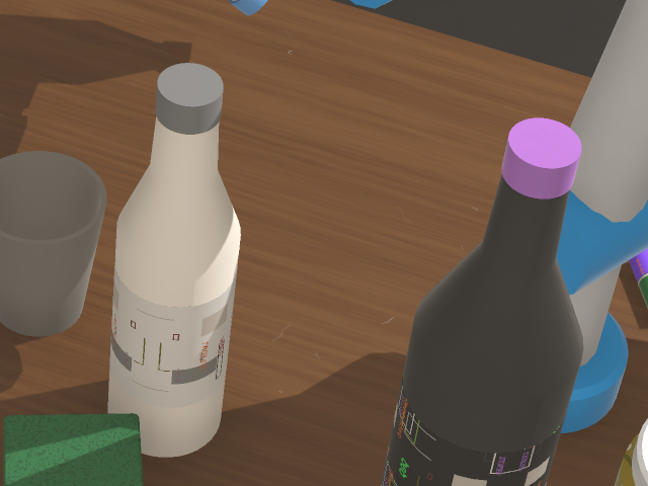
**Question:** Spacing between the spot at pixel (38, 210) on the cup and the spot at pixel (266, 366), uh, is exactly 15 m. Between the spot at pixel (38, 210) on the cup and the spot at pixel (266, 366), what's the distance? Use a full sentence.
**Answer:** I think there's been a mix-up: it looks like 15 cm, not 15 m.

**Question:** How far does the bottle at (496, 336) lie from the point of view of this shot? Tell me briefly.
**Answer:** The depth is 89.2 cm.

